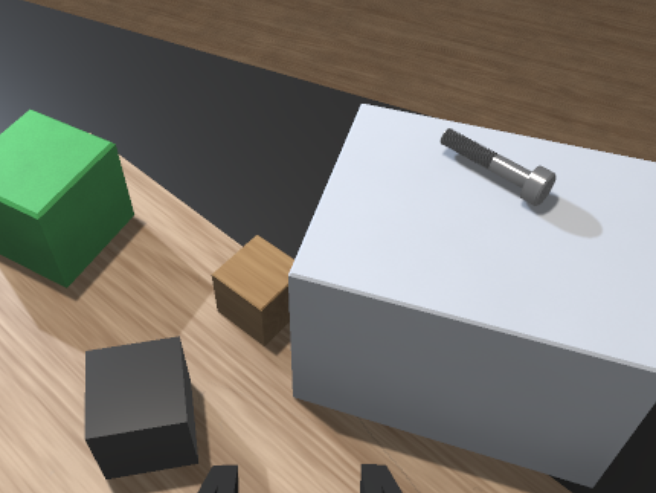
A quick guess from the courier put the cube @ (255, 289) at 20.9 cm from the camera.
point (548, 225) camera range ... 22.4 cm
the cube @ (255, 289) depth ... 26.7 cm
